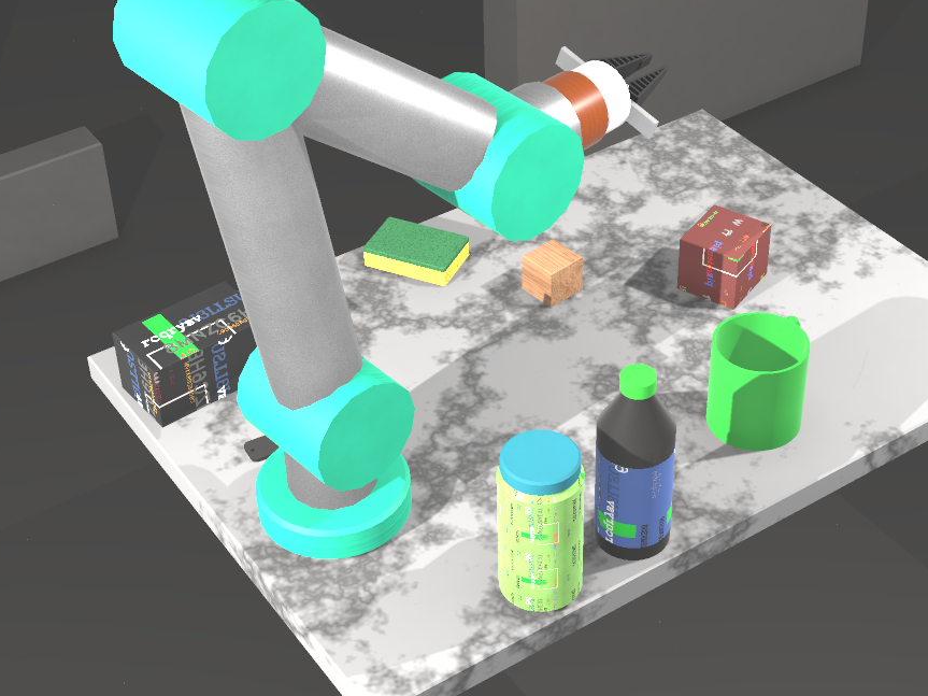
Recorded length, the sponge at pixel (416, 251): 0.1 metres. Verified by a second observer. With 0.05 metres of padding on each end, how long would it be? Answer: That comes to 0.2 metres.
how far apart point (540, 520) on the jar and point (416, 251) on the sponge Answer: Straight line: 0.5 metres.
